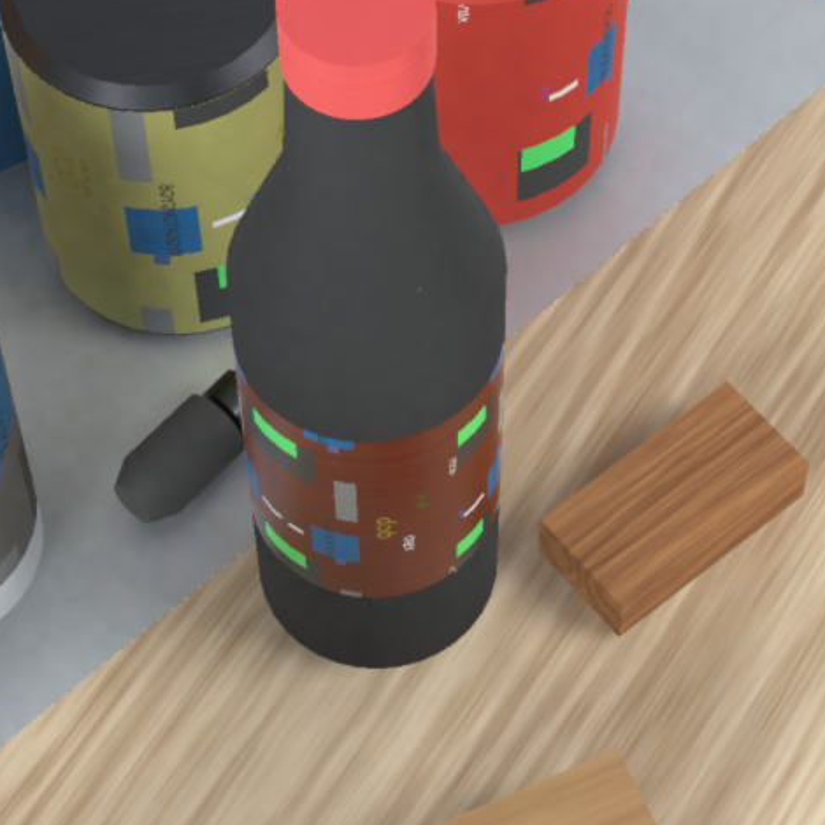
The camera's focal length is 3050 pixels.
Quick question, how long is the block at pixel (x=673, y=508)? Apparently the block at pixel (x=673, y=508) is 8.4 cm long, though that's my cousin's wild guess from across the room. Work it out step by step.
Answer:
Depth ≈ 76.0 cm
Edge pixels: (571, 584), (774, 428)
Apparent size = √((774 − 571)² + (584 − 428)²) = 256 px
True size = depth × apparent size / focal length = 76.0 × 256 / 3050 = 6.4 cm
